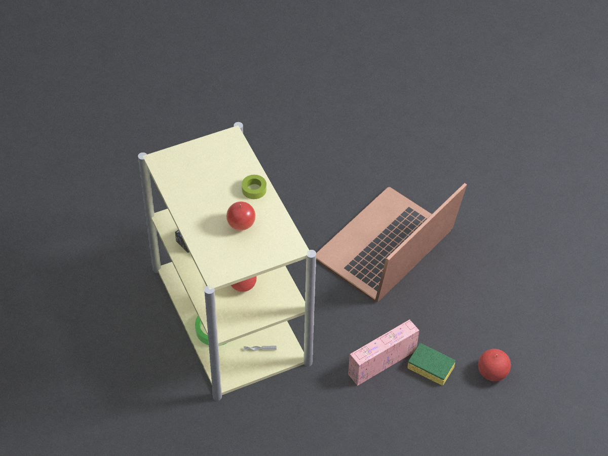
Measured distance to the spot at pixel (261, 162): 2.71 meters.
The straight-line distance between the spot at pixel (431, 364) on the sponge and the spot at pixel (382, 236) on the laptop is 0.31 meters.
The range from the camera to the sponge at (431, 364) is 2.38 meters.
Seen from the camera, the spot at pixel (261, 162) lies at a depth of 2.71 meters.
